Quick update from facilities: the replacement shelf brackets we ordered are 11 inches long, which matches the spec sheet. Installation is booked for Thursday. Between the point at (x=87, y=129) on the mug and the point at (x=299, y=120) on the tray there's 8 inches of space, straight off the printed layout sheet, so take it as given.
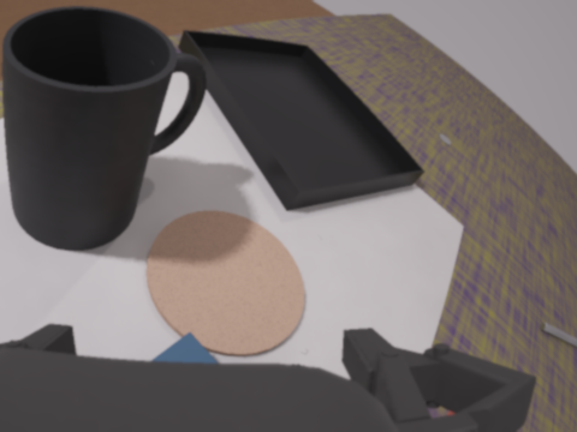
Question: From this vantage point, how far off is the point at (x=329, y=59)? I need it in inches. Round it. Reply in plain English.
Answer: Along the camera's viewing axis, the point at (x=329, y=59) is 16 inches out.

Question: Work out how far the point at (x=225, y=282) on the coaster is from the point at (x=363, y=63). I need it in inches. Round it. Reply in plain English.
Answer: The Euclidean distance from the point at (x=225, y=282) on the coaster to the point at (x=363, y=63) measures 15 inches.

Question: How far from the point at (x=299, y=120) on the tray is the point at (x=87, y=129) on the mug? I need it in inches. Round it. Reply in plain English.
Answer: Measured point to point, the point at (x=87, y=129) on the mug and the point at (x=299, y=120) on the tray are 8 inches apart.

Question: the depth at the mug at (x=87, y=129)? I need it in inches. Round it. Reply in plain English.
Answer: The depth of the mug at (x=87, y=129) is 4 inches.

